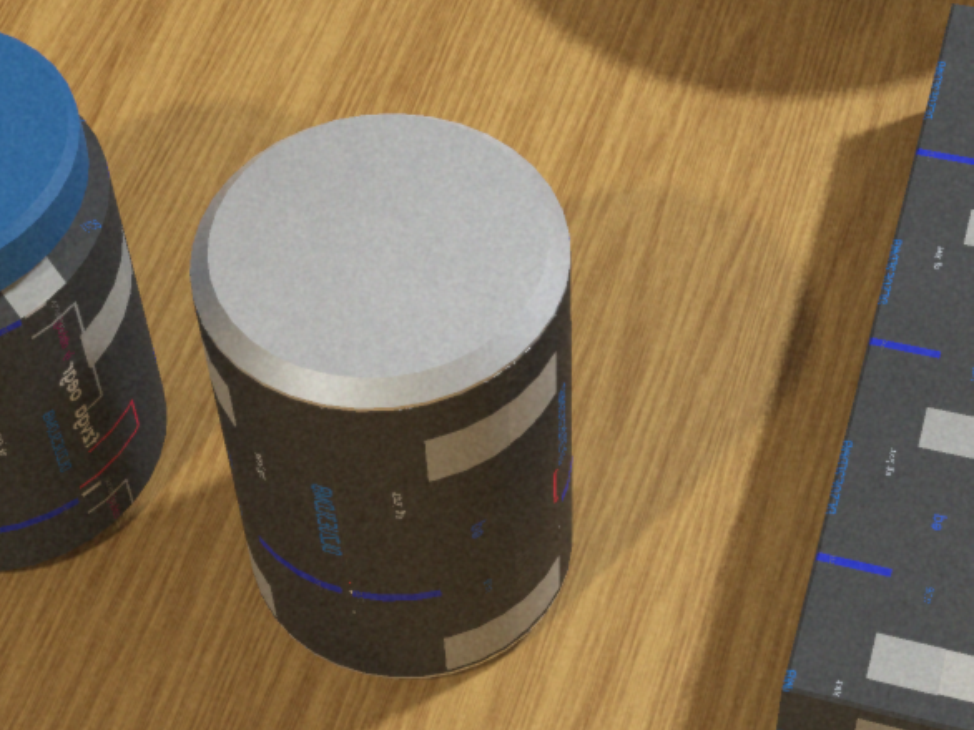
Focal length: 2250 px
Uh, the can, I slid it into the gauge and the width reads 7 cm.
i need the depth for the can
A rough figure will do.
40 cm
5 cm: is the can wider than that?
yes
